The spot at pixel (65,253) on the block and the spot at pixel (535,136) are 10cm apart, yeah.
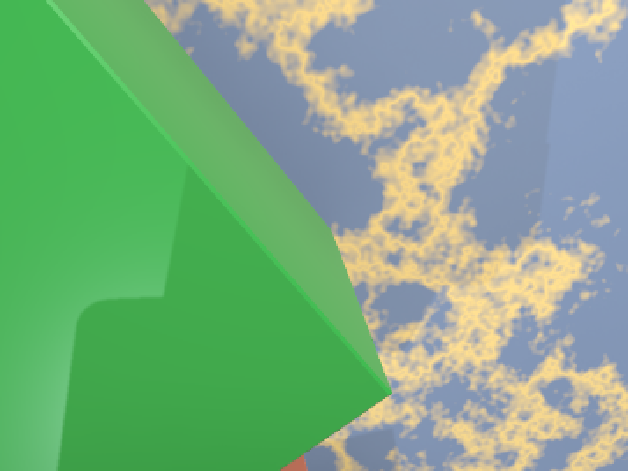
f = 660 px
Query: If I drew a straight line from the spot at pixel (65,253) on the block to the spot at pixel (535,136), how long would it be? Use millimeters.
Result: It comes to 100 mm.
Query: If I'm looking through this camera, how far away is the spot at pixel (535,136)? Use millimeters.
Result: The depth is 136 mm.
